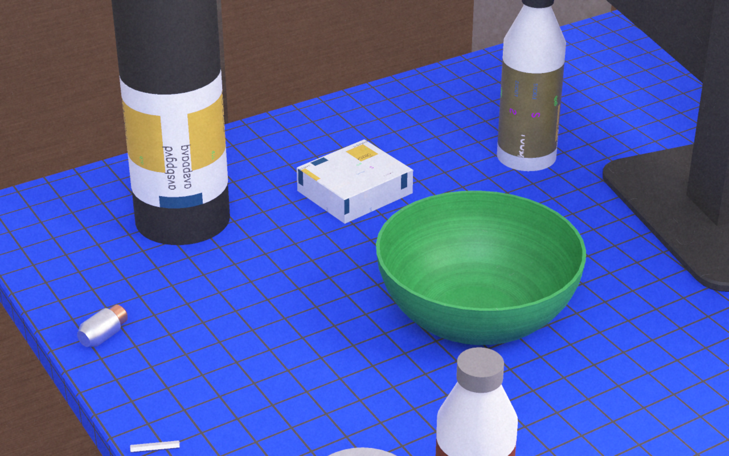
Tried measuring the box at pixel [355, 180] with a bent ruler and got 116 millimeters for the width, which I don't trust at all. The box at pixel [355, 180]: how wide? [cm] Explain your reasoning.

Depth ~ 137.3 cm
Edge pixels: (310, 199), (400, 162)
Span in the image = sqrt((400 - 310)**2 + (199 - 162)**2) = 97 px
Focal length ~ 1450 px
True span = depth * span in the image / focal length = 137.3 * 97 / 1450 = 9.2 cm
